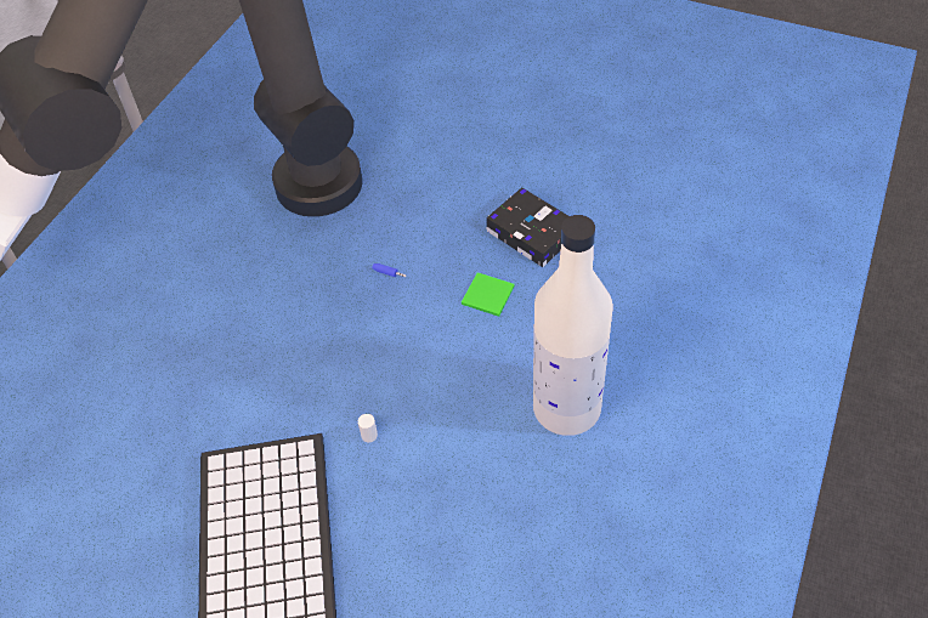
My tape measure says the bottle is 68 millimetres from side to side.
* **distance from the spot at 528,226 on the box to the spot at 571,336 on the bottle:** 304 millimetres
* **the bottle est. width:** 68 millimetres
